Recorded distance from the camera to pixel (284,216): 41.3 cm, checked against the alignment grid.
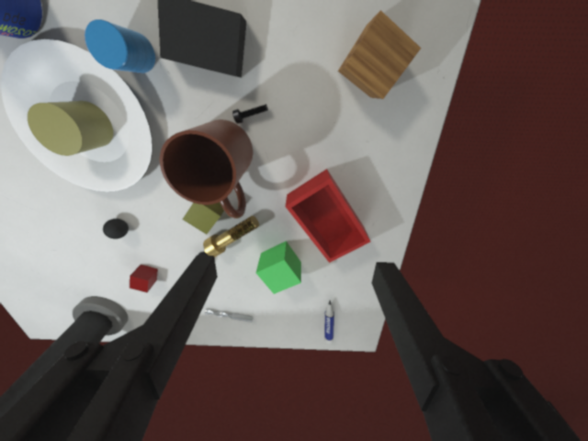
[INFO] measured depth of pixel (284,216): 41.3 cm
